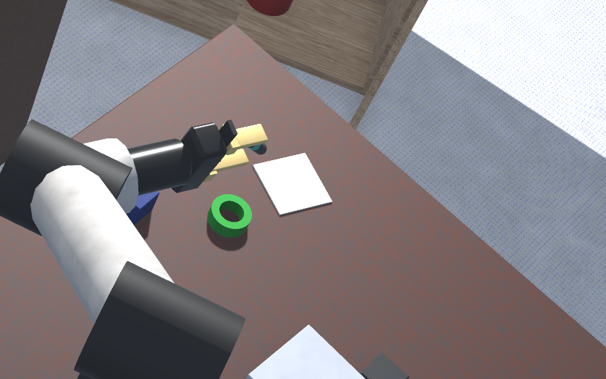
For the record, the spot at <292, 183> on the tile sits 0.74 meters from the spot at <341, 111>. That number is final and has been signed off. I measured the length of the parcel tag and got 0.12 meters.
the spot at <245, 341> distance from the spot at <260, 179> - 0.19 meters
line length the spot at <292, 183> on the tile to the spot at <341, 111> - 0.74 meters
